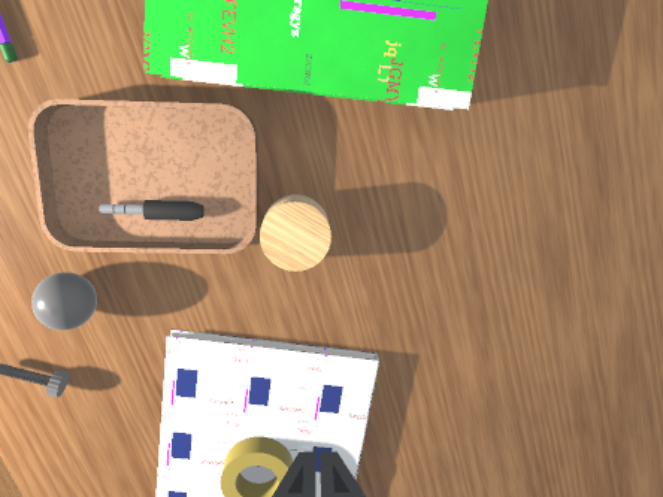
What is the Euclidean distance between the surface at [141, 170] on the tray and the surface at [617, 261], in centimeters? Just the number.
34.7
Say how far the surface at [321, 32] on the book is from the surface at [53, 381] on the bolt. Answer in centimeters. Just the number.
30.2
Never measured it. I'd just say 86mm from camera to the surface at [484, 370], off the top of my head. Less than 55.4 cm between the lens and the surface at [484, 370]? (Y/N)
Y.
